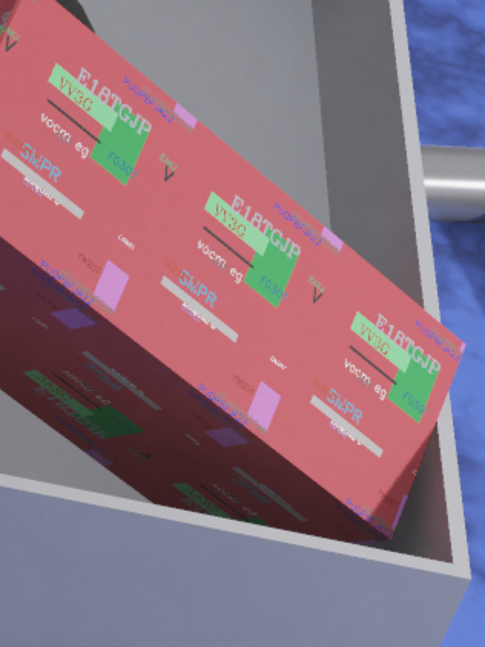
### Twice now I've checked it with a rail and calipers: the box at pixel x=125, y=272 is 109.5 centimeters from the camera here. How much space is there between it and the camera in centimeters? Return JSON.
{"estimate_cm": 109.5}

